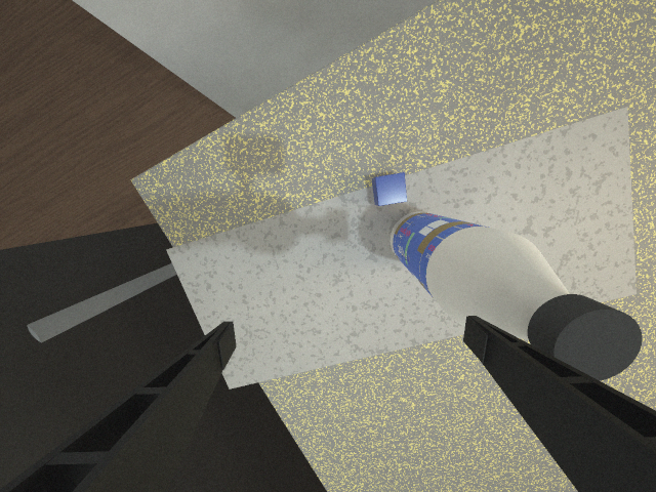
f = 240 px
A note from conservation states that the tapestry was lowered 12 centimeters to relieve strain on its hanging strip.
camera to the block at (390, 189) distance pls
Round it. 25 centimeters
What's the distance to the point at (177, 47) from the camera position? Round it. 51 centimeters
